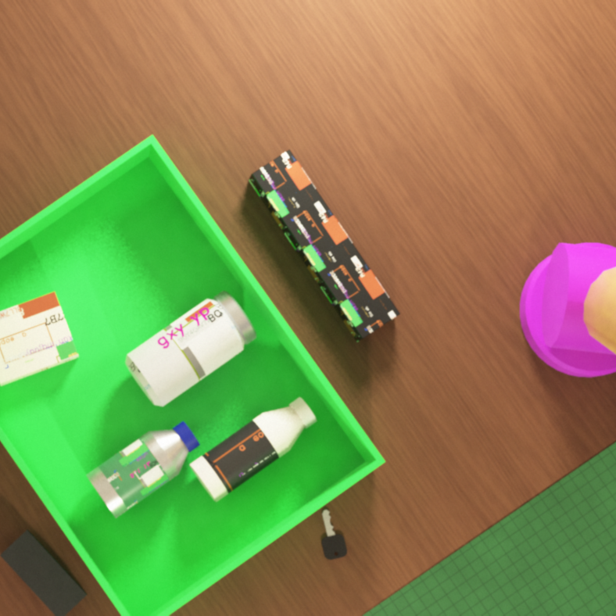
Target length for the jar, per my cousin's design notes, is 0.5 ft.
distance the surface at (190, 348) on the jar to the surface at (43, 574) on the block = 0.9 ft
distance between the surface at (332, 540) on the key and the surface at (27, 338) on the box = 1.2 ft
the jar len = 0.4 ft
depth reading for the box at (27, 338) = 6.2 ft
